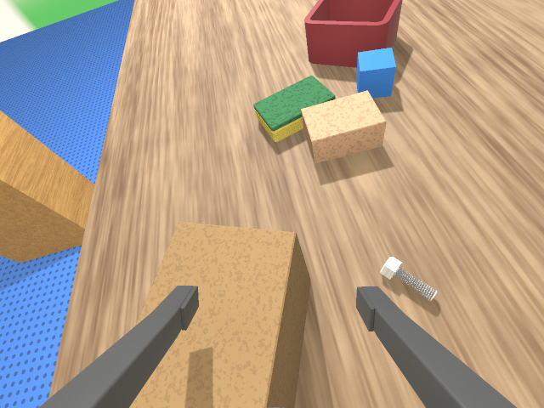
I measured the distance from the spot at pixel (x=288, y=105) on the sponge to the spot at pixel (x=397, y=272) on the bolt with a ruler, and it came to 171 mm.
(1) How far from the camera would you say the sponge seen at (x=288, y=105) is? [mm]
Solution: 256
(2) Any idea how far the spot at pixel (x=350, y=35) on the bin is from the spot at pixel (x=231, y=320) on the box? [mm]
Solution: 282
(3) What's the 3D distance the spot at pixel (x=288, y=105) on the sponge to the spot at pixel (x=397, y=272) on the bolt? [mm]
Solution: 171
